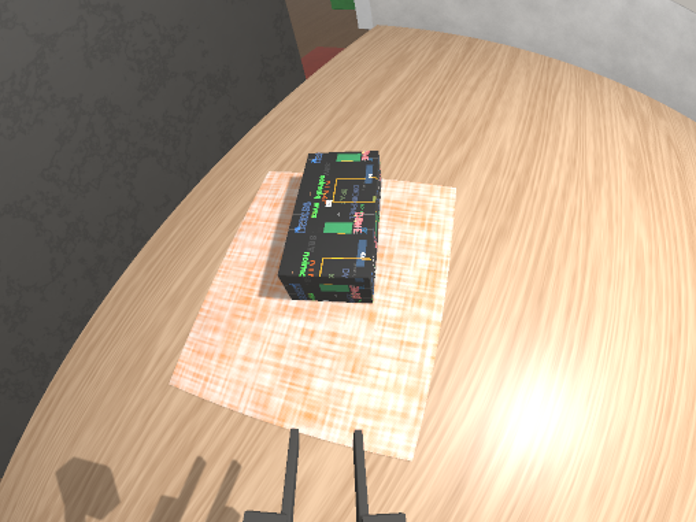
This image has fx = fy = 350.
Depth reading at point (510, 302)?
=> 297 mm
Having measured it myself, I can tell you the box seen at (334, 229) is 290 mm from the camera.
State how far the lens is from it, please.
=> 290 mm
